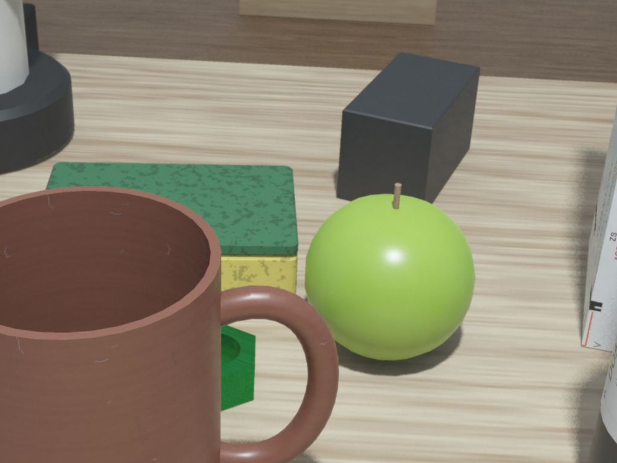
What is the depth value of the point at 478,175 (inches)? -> 22.9
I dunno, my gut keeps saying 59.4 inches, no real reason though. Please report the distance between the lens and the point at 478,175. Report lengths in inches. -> 22.9
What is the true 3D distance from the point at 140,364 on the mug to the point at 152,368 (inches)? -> 0.2
